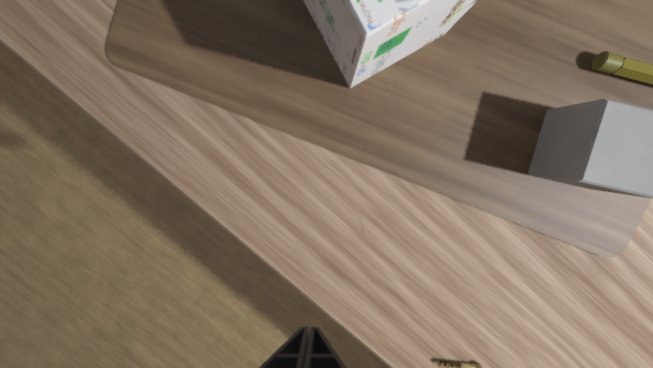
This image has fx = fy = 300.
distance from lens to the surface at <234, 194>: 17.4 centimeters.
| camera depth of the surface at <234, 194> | 17.4 centimeters. |
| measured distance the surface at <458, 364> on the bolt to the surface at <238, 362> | 89.4 centimeters. |
